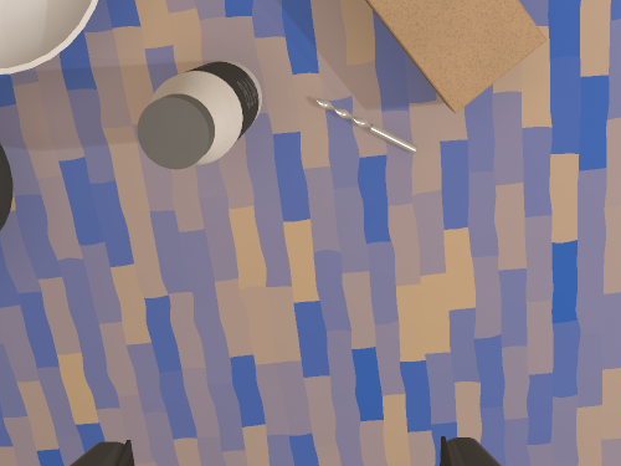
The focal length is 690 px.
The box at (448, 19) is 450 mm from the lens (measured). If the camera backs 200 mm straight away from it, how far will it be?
650 mm
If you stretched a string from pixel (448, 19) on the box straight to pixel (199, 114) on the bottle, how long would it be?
184 mm
